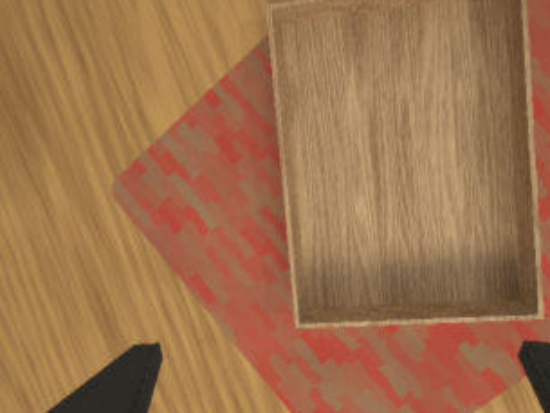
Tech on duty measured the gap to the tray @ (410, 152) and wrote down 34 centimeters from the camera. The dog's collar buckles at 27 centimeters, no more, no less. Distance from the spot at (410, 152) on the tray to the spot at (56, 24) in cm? 29.7 centimetres
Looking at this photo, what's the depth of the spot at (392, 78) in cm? 33.8 centimetres
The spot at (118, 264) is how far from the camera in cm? 40 centimetres
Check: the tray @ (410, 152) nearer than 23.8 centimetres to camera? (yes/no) no
